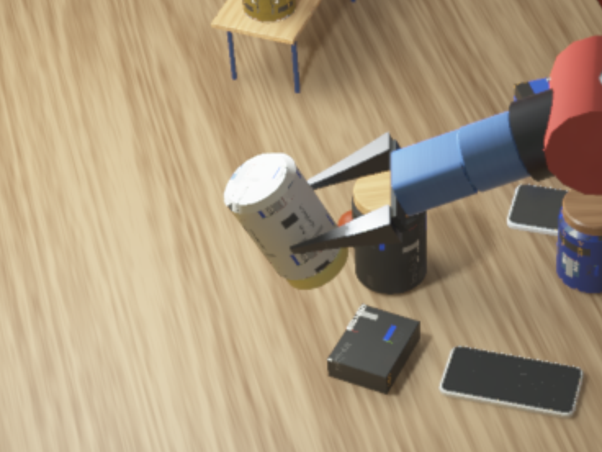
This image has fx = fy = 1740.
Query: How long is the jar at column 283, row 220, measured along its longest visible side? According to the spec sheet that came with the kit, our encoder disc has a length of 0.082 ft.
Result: ~0.4 ft
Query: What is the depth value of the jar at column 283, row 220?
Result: ~4.8 ft
